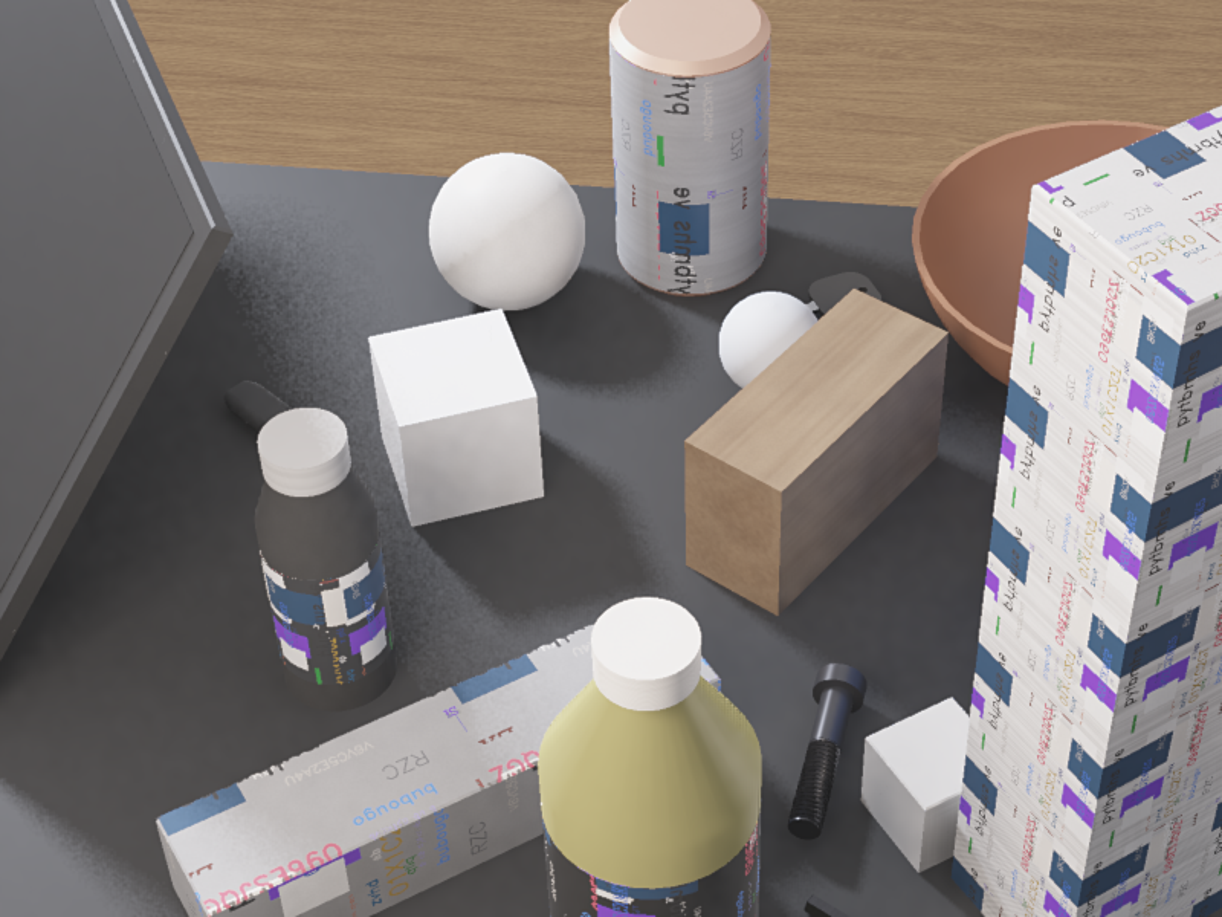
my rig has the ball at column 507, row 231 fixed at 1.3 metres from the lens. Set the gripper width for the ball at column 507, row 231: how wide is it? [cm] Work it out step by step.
Distance = 130.0 cm (from the question)
Edges: (429, 232), (584, 232)
Size in pixels = 584 - 429 = 155 px
Focal length ≈ 2340 px
Real size = distance × size in pixels / focal length = 130.0 × 155 / 2340 = 8.6 cm
